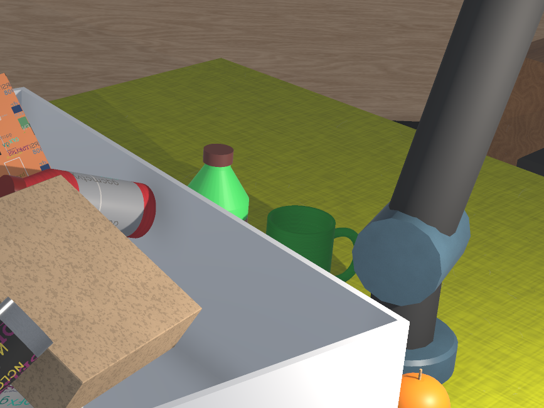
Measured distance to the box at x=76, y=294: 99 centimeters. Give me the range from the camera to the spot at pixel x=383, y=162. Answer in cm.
176.1
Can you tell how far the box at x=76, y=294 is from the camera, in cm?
99
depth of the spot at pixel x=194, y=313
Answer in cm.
105.6
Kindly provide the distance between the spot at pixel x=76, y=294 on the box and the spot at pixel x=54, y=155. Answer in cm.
42
